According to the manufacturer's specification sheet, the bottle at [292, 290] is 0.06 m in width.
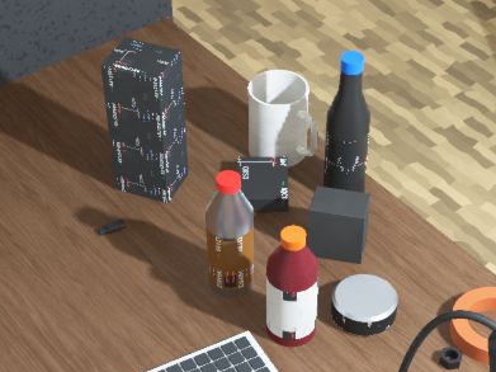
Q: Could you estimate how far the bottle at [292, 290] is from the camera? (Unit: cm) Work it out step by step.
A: True size ≈ 6.0 cm, as given
Opposite edges: (267, 286), (317, 286)
Size in the image = 317 − 267 = 50 px
Focal length ≈ 1170 px
Distance from the camera = focal length × true size / size in the image = 1170 × 6.0 / 50 = 140.4 cm
